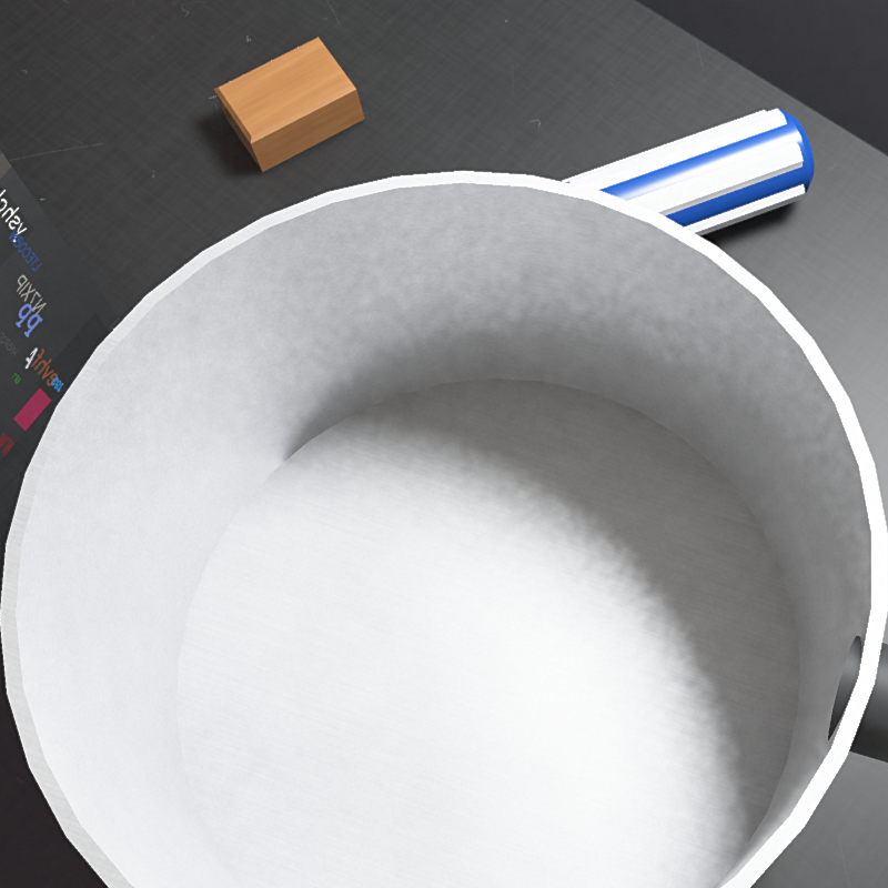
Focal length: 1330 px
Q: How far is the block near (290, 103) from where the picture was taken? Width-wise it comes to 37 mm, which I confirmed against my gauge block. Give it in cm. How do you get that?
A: Physical size = 3.7 cm (from the question)
Edge pixels: (236, 132), (345, 75)
Size in pixels = √((345 - 236)² + (132 - 75)²) = 123 px
Depth = focal length × physical size / size in pixels = 1330 × 3.7 / 123 = 40.0 cm
